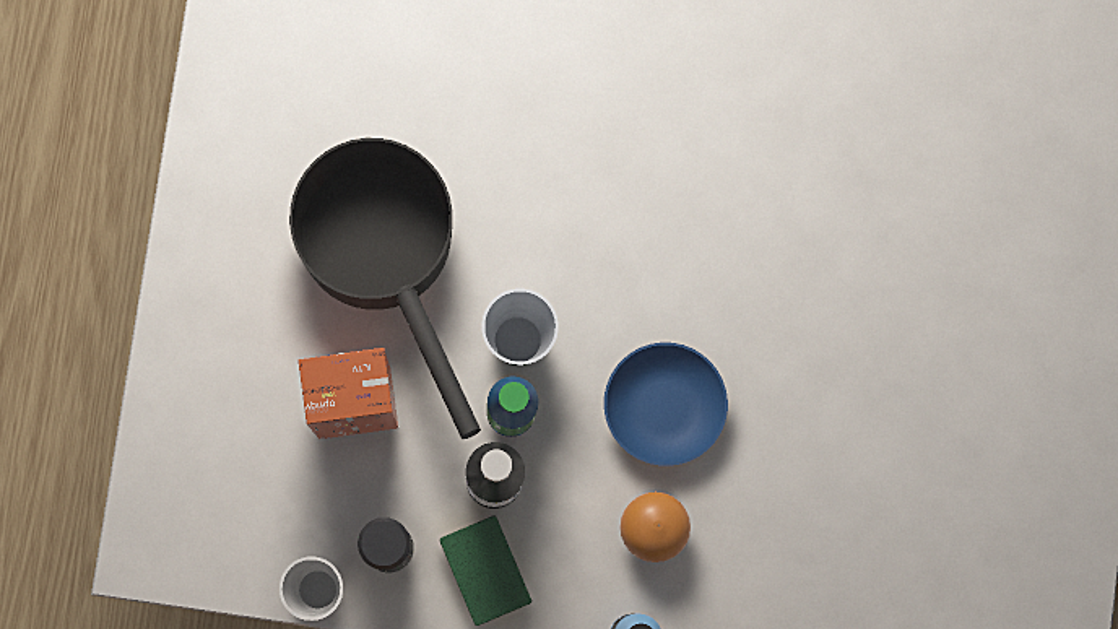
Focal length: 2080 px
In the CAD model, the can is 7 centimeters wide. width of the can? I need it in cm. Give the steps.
True size = 7.0 cm, as given
So the width is 7.0 cm.
